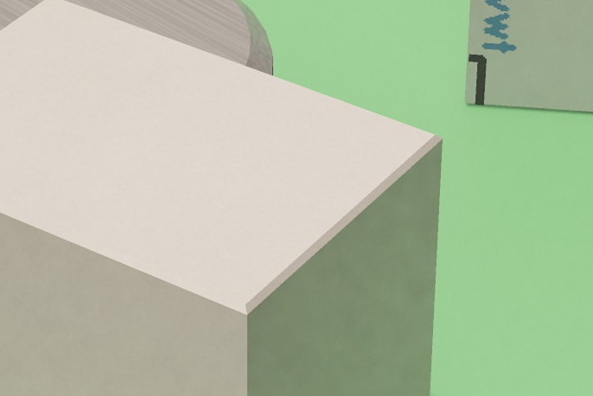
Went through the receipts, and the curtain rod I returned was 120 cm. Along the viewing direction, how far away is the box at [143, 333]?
34.6 cm
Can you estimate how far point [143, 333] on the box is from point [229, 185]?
2.4 cm
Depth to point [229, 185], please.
35.4 cm
